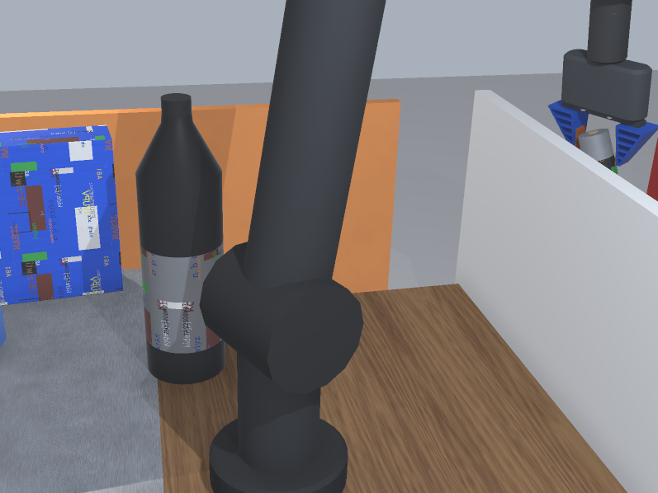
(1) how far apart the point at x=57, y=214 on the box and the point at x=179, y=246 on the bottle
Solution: 10.4 inches
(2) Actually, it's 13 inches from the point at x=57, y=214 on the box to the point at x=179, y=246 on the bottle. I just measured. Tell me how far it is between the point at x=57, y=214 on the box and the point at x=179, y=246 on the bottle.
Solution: 13 inches
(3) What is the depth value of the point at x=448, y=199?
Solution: 189.5 inches
